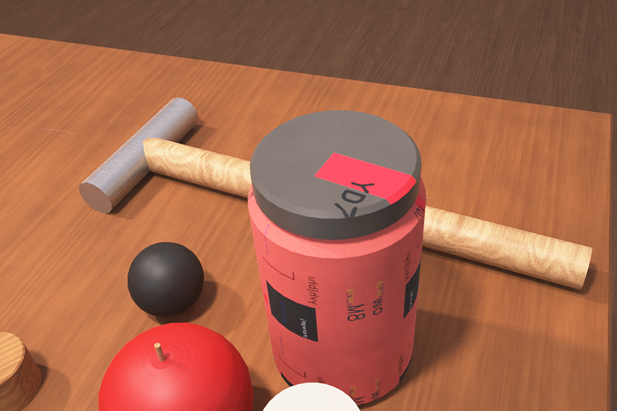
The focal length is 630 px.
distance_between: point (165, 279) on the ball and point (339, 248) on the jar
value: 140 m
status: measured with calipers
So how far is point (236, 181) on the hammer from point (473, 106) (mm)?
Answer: I get 208 millimetres.
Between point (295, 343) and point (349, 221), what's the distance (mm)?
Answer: It's about 84 millimetres.
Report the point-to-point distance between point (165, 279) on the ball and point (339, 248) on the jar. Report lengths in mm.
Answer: That 140 m doesn't fit this picture. I'd estimate 136 millimetres.
